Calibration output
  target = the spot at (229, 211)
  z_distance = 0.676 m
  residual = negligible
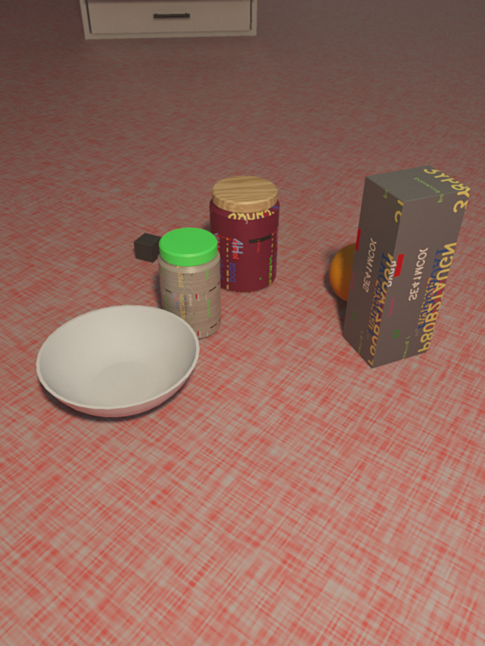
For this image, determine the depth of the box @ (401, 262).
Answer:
0.549 m.
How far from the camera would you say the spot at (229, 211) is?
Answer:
0.676 m.
